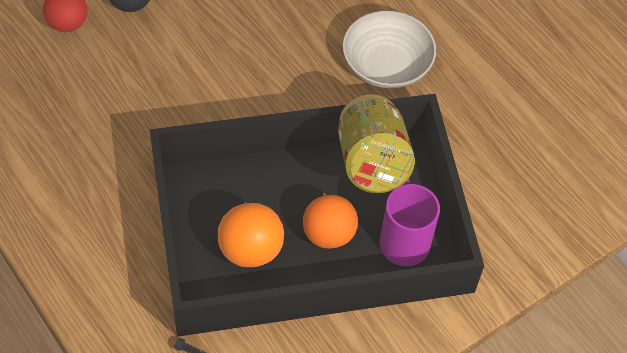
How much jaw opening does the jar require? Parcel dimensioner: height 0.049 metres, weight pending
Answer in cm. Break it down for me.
Distance ≈ 148.2 cm
Endpoints: (342, 151), (408, 136)
Size in pixels = √((408 - 342)² + (151 - 136)²) = 68 px
Focal length ≈ 1210 px
True size = distance · size in pixels / focal length = 148.2 · 68 / 1210 = 8.3 cm
